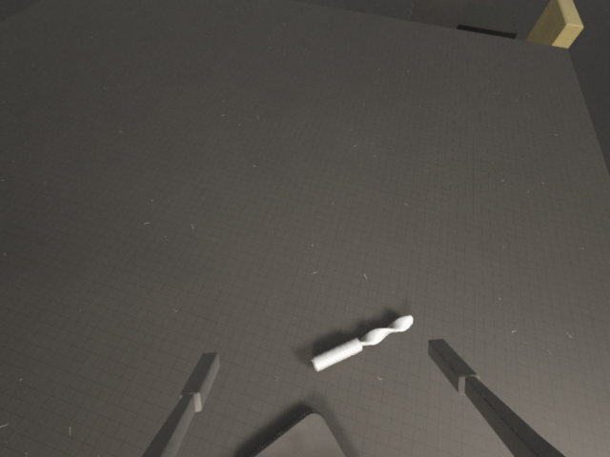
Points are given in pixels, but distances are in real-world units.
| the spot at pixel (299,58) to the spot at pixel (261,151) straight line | 21.6 cm |
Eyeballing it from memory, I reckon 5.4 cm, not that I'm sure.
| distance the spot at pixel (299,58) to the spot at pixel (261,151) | 21.6 cm |
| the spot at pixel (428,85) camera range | 44.1 cm |
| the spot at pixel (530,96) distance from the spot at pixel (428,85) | 15.1 cm |
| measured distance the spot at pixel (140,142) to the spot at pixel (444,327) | 39.3 cm |
